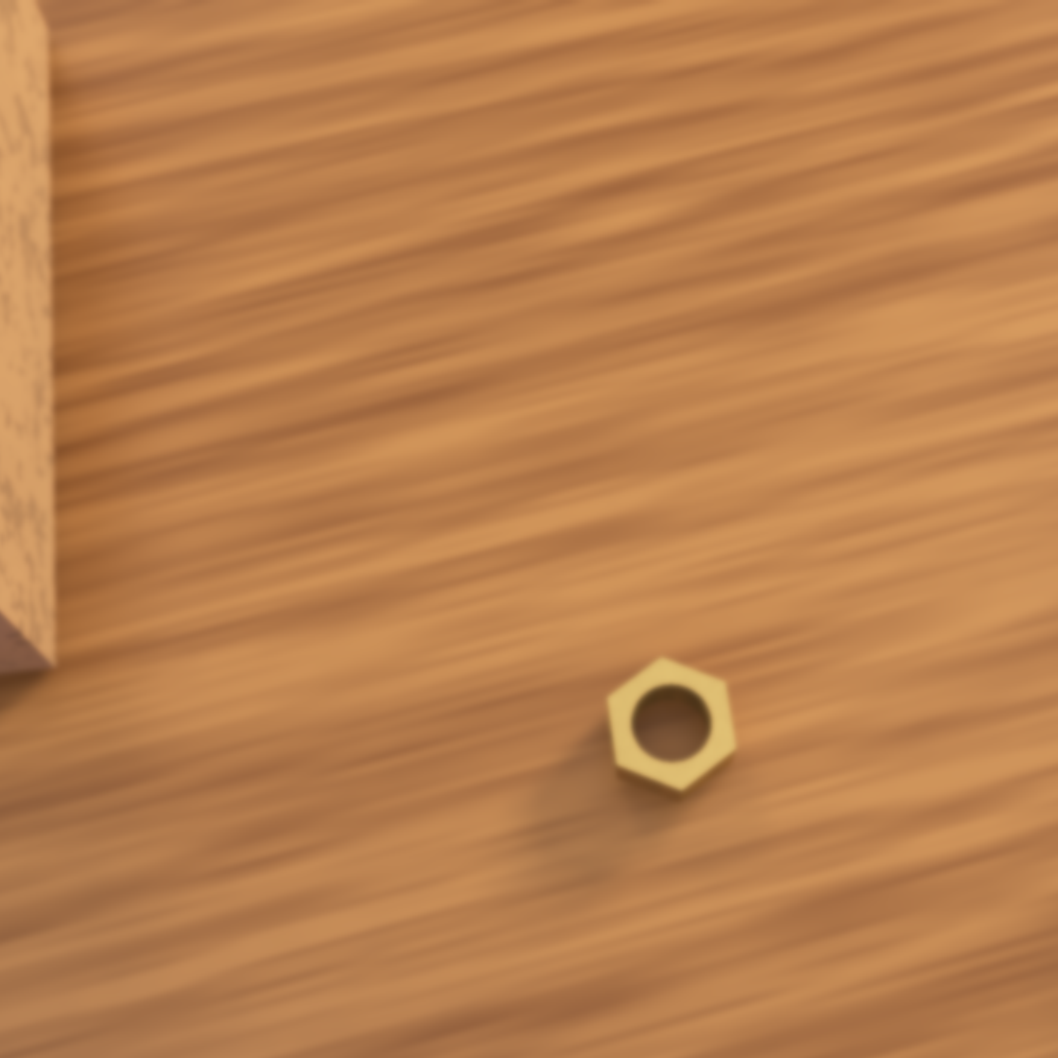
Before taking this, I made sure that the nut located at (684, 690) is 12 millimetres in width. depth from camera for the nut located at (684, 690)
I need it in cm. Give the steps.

Physical size: about 1.2 cm (from the question)
Edges: (612, 738), (729, 721)
Apparent size = sqrt((729 - 612)^2 + (738 - 721)^2) = 118 px
Focal length: about 1880 px
Depth = focal length * physical size / apparent size = 1880 * 1.2 / 118 = 19.1 cm
